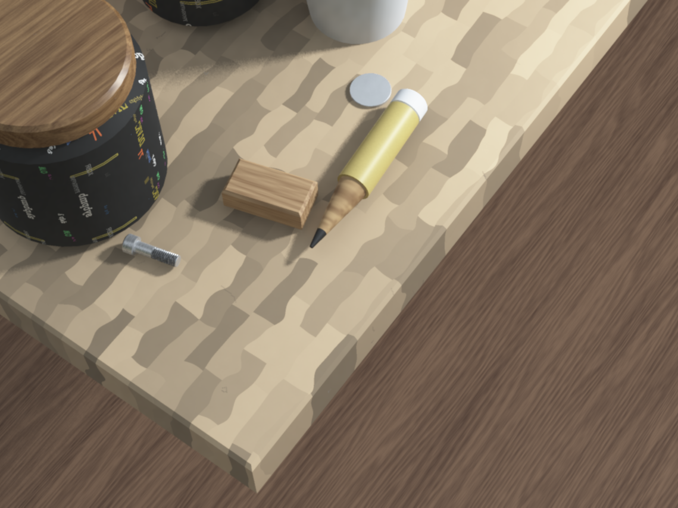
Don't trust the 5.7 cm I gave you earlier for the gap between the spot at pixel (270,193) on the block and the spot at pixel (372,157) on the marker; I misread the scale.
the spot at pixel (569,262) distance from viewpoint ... 143.4 cm
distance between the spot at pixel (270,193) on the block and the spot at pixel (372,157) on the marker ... 5.2 cm
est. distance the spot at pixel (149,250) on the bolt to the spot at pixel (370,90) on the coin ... 14.2 cm
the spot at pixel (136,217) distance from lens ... 63.7 cm
